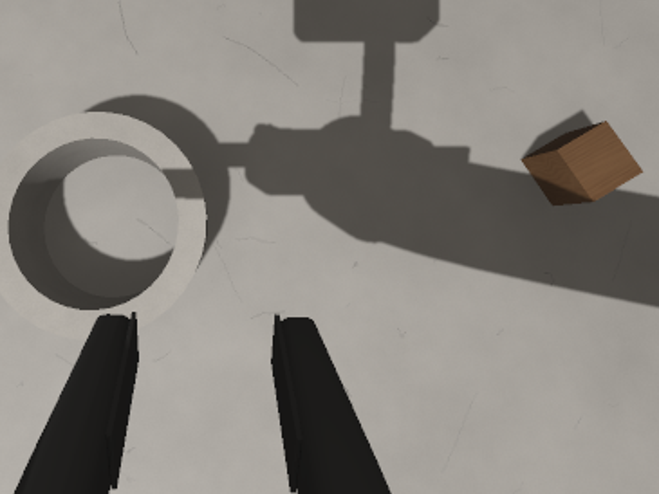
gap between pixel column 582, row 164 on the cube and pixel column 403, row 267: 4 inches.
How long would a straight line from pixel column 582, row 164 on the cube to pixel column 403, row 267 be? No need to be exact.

4 inches.

